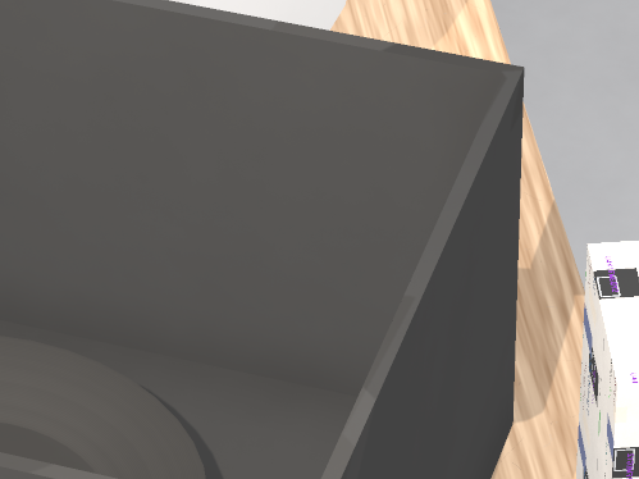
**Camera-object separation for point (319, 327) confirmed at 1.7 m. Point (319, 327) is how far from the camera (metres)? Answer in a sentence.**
Relative to the camera, point (319, 327) sits at a depth of 1.7 m.

